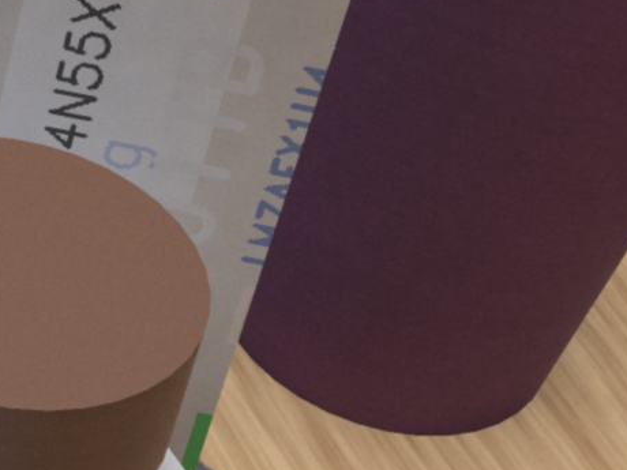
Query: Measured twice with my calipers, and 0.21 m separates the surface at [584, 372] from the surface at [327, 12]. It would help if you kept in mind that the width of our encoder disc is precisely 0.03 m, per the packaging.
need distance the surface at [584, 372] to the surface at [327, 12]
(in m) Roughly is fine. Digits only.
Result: 0.21
